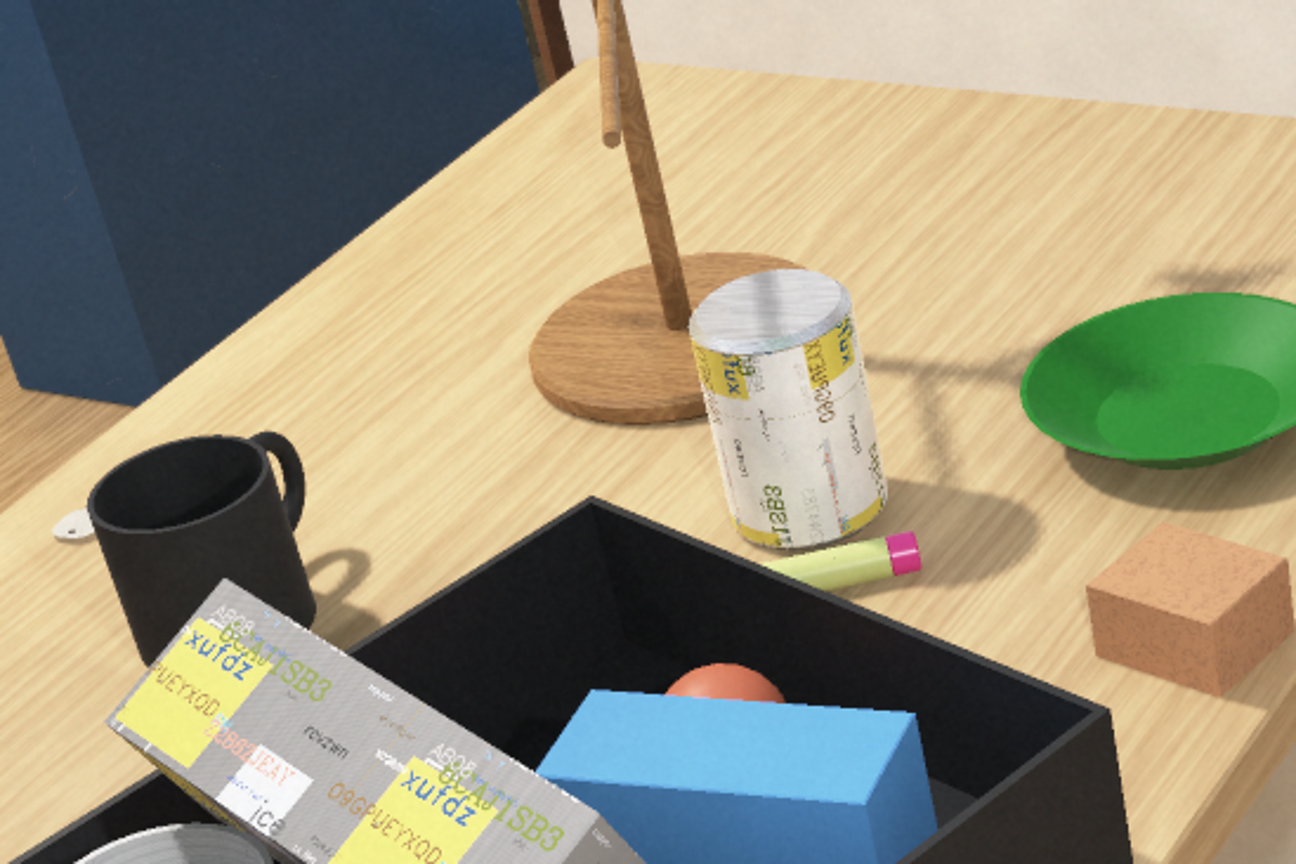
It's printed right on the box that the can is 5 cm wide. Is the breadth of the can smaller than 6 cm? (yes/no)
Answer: yes
